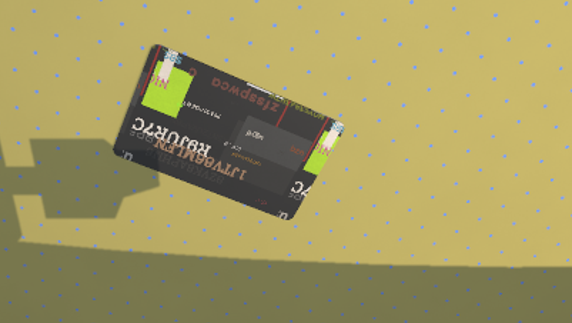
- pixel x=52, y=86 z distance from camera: 22.8 cm
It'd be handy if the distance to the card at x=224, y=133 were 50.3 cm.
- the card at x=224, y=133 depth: 24.1 cm
